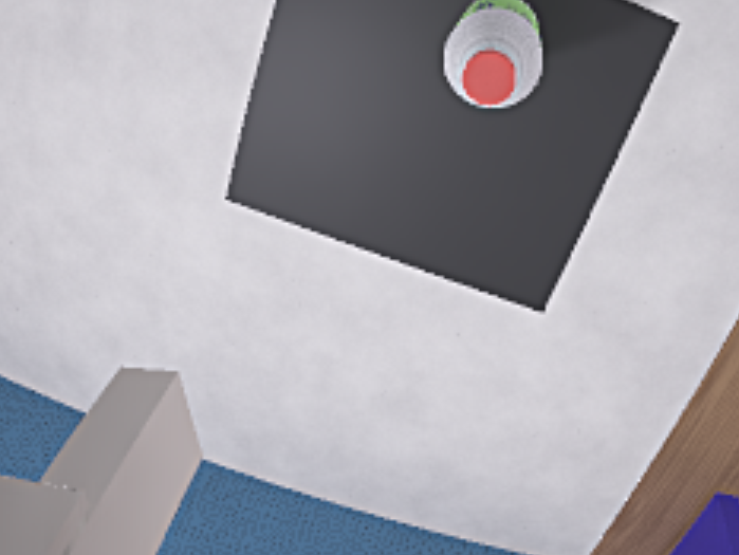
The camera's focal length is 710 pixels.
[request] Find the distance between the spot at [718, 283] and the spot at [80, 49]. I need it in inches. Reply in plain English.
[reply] Between the spot at [718, 283] and the spot at [80, 49], the distance is 25.9 inches.
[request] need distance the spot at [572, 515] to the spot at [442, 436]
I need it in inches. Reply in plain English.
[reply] Taking depth into account, the spot at [572, 515] and the spot at [442, 436] are 7.7 inches apart.
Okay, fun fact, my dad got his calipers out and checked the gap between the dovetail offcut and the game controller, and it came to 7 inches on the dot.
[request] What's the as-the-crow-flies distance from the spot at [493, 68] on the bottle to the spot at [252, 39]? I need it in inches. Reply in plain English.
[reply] In the real scene, the spot at [493, 68] on the bottle and the spot at [252, 39] are separated by 11.7 inches, point to point.
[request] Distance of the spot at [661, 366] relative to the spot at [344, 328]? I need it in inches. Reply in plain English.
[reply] Straight-line distance, the spot at [344, 328] to the spot at [661, 366]: 12.8 inches.
